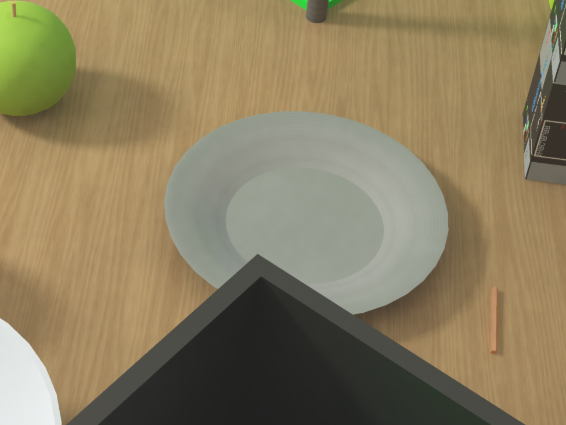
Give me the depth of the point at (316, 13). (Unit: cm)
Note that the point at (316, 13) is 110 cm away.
110 cm.
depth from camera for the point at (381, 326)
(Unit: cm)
Roughly 89.2 cm.
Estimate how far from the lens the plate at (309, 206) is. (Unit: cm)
Roughly 95.6 cm.
